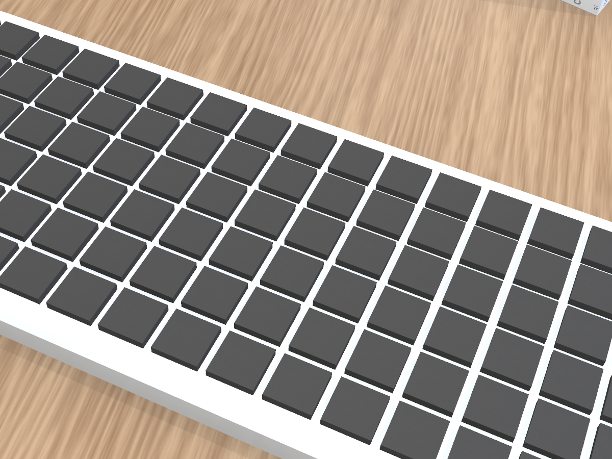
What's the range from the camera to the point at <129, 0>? Roughly 41.4 cm.
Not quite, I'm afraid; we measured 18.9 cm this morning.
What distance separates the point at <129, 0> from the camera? 18.9 cm.
